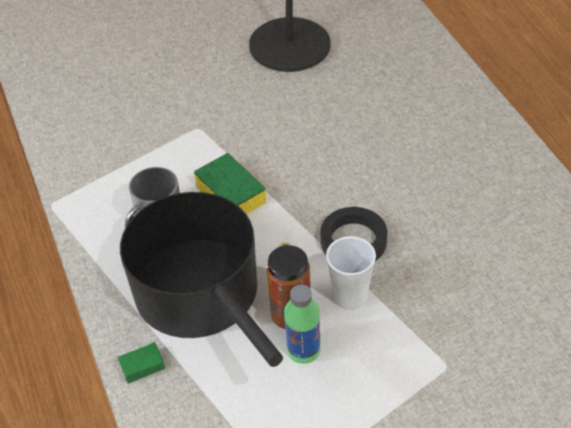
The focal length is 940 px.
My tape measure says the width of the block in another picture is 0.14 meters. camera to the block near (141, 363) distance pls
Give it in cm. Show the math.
Real span: about 5.8 cm
Endpoints: (122, 370), (160, 355)
Apparent span = sqrt((160 - 122)^2 + (370 - 355)^2) = 41 px
Distance from the camera = focal length * real span / apparent span = 940 * 5.8 / 41 = 133.0 cm
